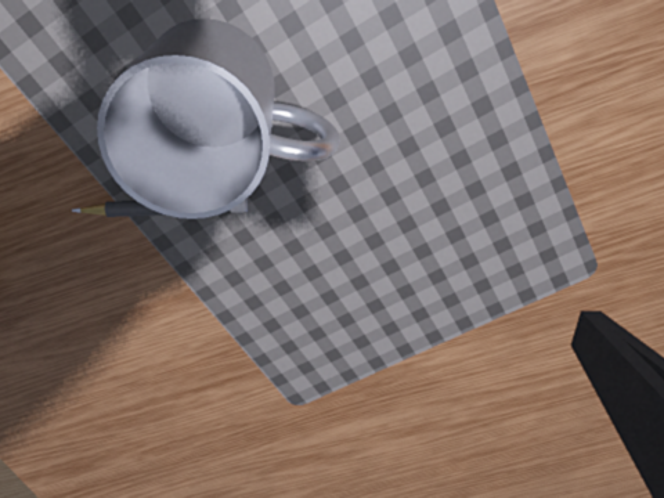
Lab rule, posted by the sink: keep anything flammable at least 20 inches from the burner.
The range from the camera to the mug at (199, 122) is 13 inches.
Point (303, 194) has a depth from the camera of 15 inches.
